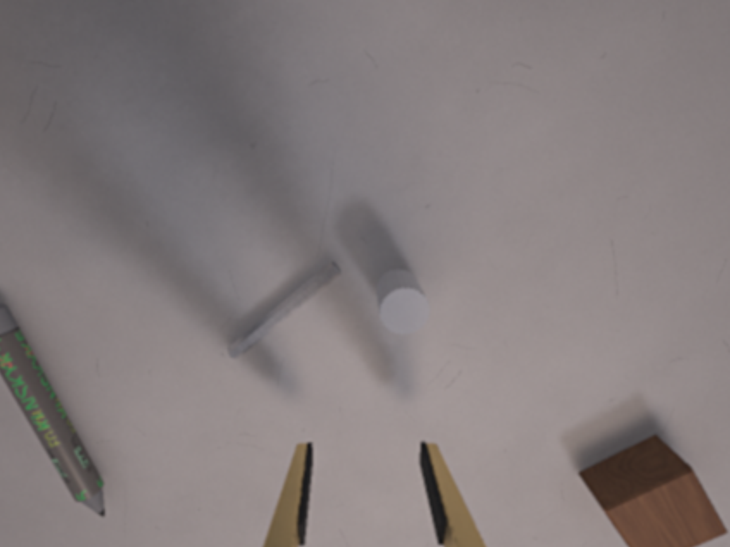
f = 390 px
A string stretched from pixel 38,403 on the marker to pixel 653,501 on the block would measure 9.9 inches.
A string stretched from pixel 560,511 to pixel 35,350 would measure 9.7 inches.
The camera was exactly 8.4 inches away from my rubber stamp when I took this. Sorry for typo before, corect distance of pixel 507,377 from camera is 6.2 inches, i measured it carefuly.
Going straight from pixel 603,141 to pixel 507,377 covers 3.6 inches.
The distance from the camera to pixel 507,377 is 6.2 inches.
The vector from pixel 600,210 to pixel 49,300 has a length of 8 inches.
